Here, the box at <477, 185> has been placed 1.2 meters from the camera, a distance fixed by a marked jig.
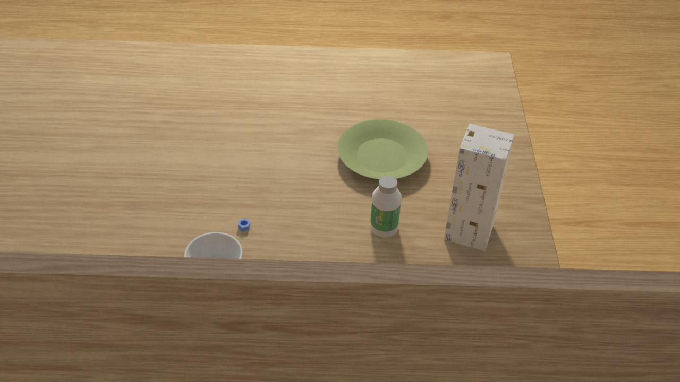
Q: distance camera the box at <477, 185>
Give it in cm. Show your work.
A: Depth ≈ 120.0 cm, as given
So the depth is 120.0 cm.
